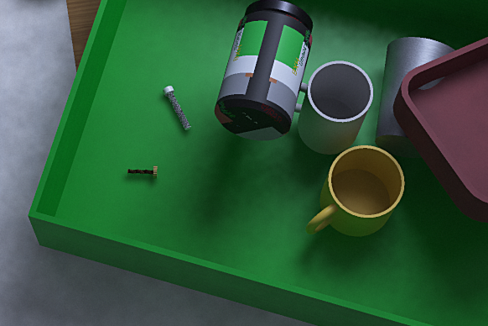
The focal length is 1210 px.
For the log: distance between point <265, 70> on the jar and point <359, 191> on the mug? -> Around 0.7 feet.
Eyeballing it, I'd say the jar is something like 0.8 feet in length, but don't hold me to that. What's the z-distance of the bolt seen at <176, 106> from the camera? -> Around 4.6 feet.
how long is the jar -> Around 0.5 feet.
